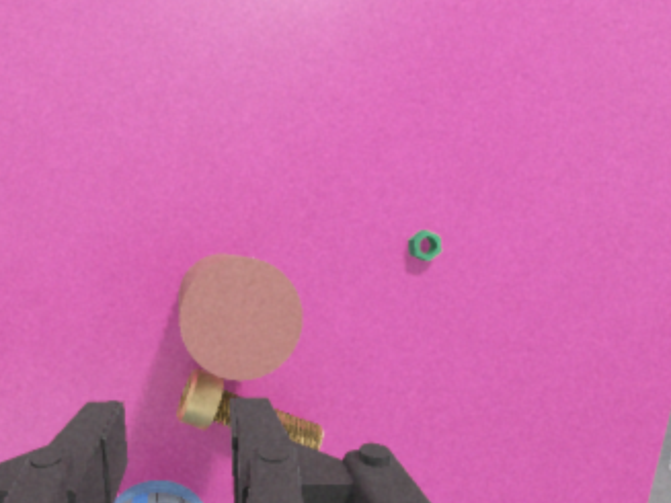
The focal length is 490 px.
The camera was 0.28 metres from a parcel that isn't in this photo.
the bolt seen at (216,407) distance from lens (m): 0.251
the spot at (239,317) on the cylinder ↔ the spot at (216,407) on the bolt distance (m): 0.08
